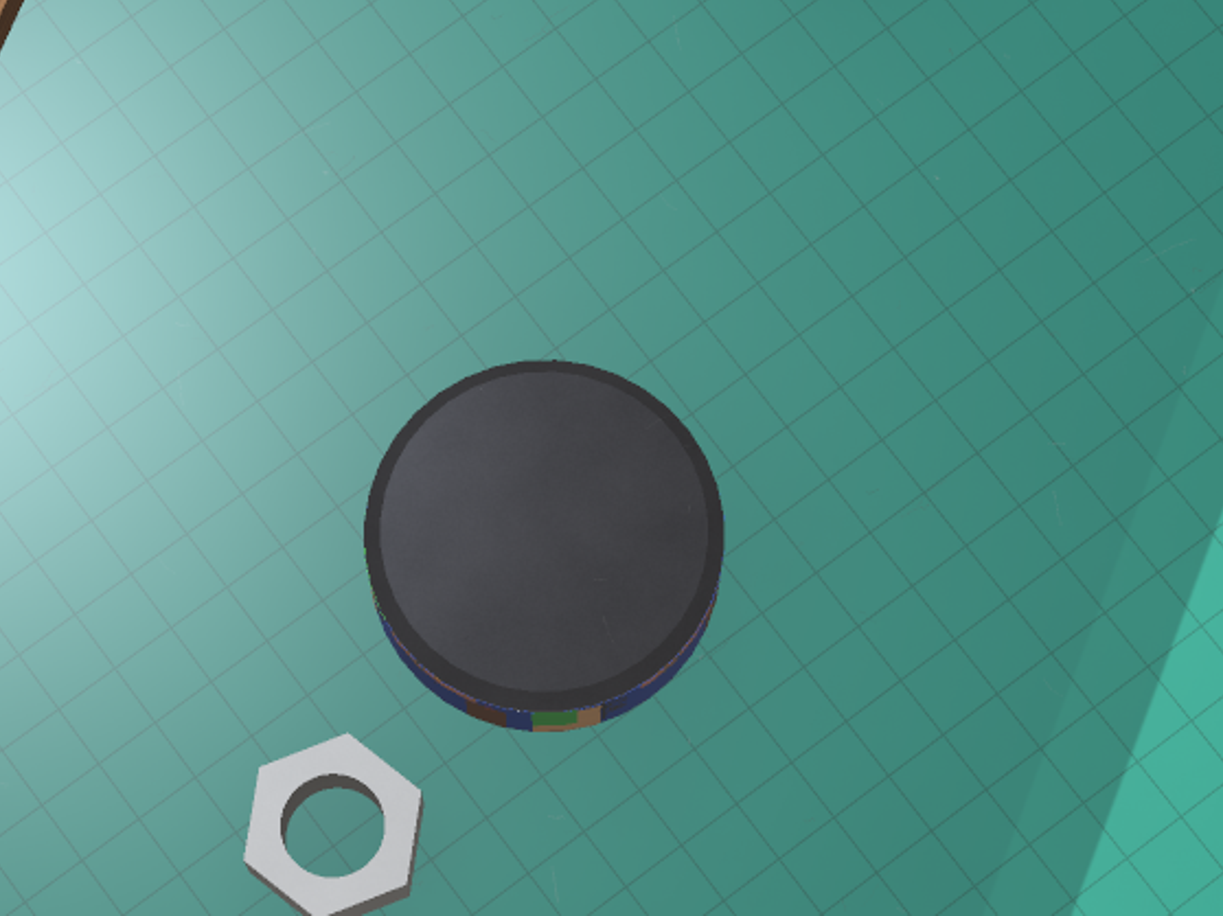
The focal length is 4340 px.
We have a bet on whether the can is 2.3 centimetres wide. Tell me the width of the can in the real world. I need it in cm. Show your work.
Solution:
Distance ~ 101.9 cm
Endpoints: (364, 545), (724, 545)
Span in pixels = 724 - 364 = 360 px
Actual span = distance * span in pixels / focal length = 101.9 * 360 / 4340 = 8.5 cm
